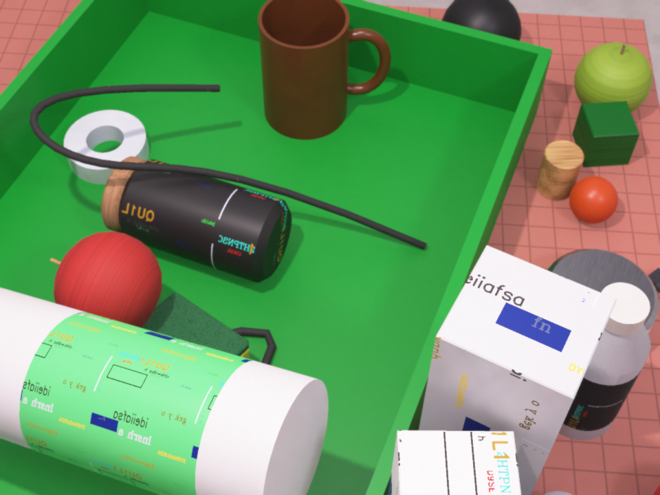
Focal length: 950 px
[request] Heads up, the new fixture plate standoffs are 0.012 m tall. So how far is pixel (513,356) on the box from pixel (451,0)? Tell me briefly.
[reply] approx 1.66 m
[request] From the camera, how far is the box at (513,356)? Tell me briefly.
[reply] Looks like 0.46 m.
